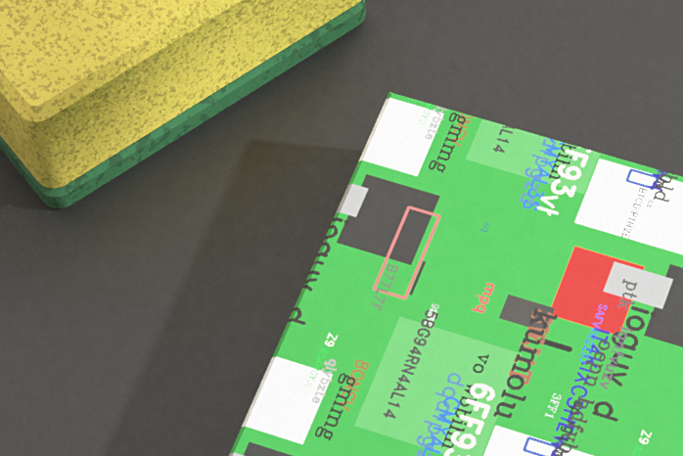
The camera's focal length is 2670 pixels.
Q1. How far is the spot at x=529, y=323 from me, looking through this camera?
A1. Approx. 453 millimetres

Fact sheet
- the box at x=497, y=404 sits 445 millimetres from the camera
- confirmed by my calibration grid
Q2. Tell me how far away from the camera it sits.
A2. 445 millimetres

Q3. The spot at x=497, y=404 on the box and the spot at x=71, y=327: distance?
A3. Approx. 83 millimetres

